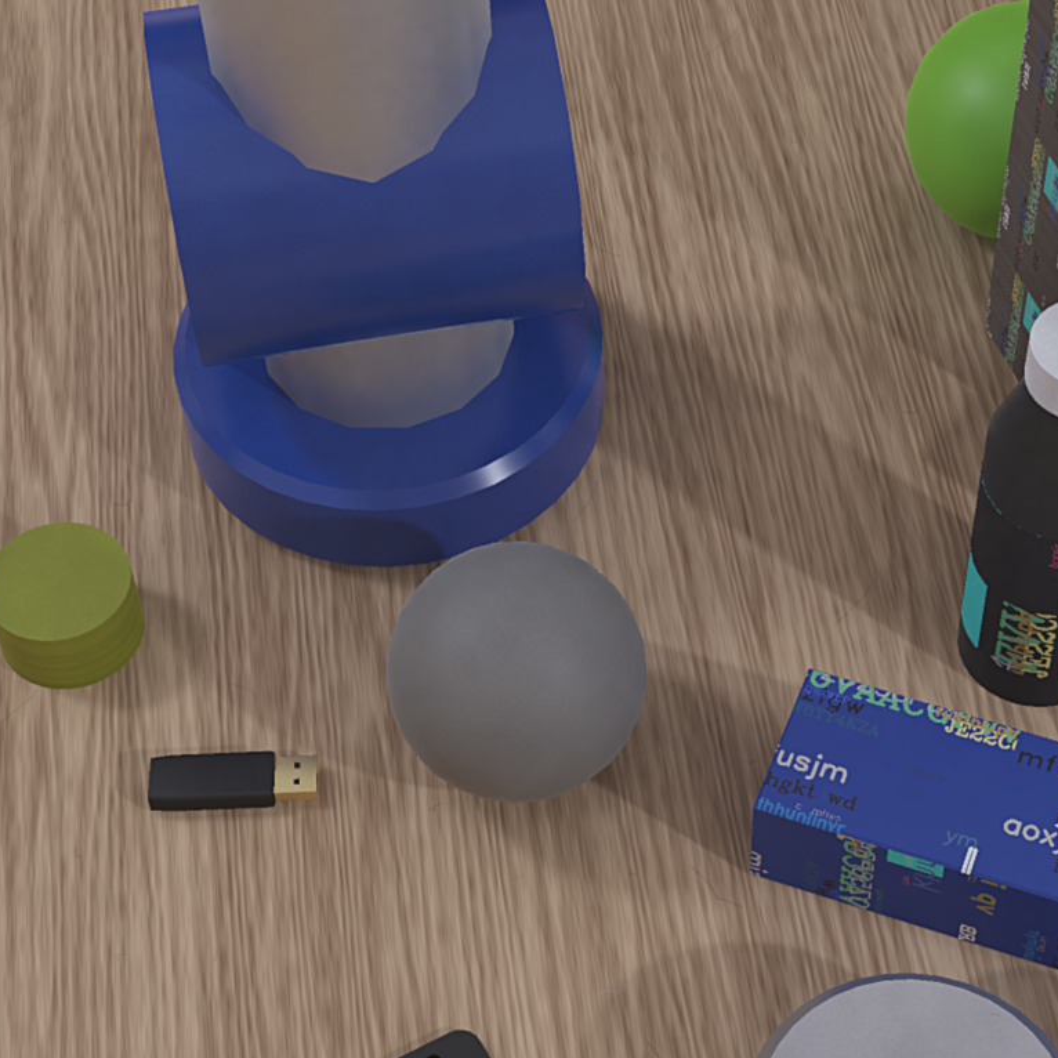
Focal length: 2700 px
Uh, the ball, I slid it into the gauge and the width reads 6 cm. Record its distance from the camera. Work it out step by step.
True span ≈ 6.0 cm (as stated)
Opposite edges: (386, 671), (645, 671)
Span in the image = 645 − 386 = 259 px
Distance = focal length × true span / span in the image = 2700 × 6.0 / 259 = 62.5 cm
